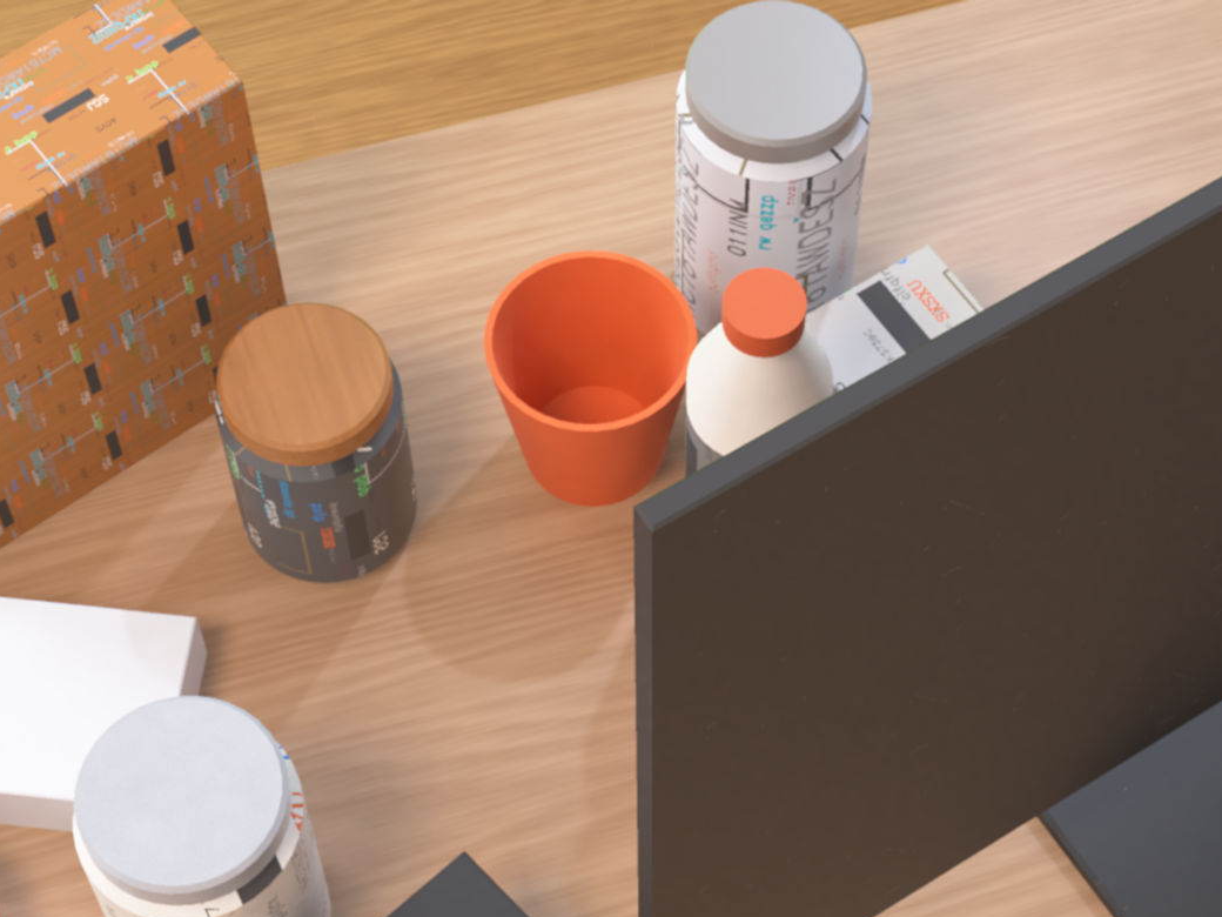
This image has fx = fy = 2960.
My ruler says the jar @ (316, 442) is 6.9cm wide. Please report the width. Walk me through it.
Actual size = 6.9 cm (given)
There's nothing to calculate: the width is 6.9 cm.
